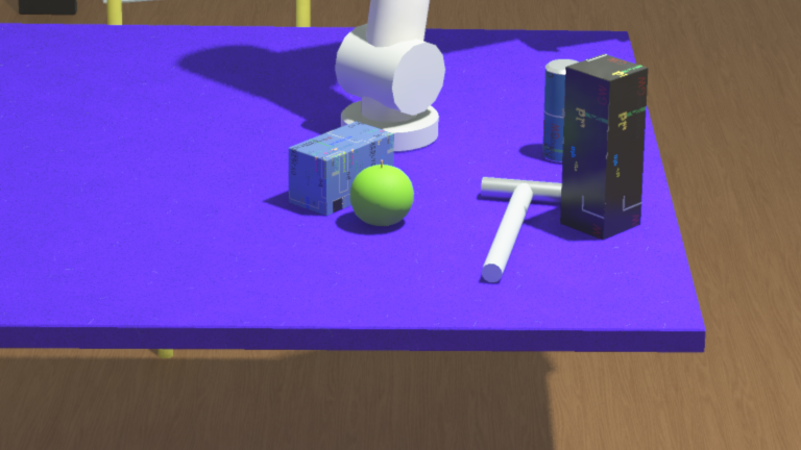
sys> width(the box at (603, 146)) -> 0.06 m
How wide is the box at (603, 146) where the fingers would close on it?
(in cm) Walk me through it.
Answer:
Real size ≈ 6.0 cm (given)
There's nothing to calculate: the width is 6.0 cm.
